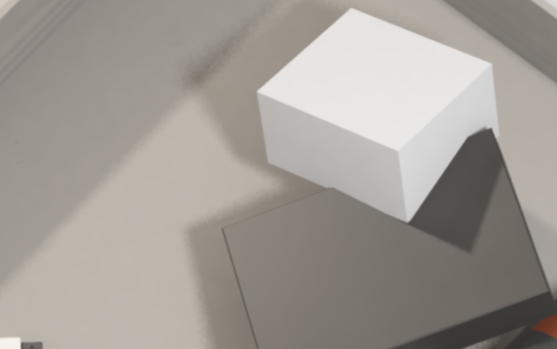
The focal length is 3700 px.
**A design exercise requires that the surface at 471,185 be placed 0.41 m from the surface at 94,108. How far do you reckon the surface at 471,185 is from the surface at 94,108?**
Estimated: 0.25 m.

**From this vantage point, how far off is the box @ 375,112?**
Depth: 2.01 m.

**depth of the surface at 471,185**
Around 2.02 m.

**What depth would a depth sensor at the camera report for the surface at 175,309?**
About 2.08 m.

